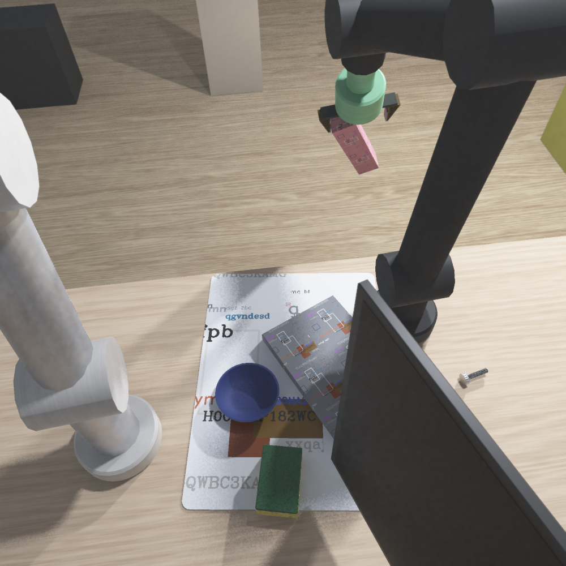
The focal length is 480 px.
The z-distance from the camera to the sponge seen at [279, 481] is 66.3 centimeters.
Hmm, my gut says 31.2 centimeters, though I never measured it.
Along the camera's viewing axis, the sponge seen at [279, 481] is 66.3 centimeters out.
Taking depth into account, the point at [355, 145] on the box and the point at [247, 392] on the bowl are 51.4 centimeters apart.
